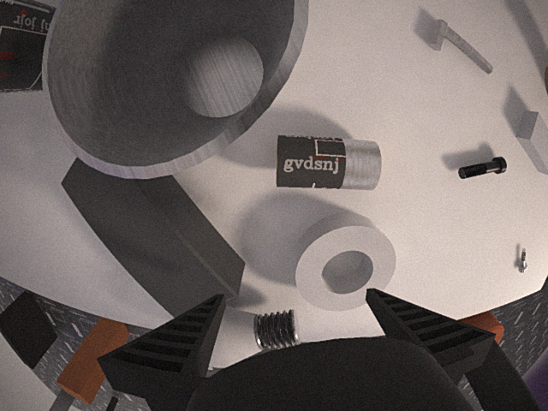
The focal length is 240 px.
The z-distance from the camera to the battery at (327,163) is 106 mm.
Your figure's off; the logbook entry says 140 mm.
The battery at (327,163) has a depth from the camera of 140 mm.
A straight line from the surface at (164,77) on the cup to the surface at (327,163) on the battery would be 121 mm long.
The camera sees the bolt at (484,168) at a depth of 157 mm.
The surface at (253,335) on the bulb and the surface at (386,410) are 172 mm apart.
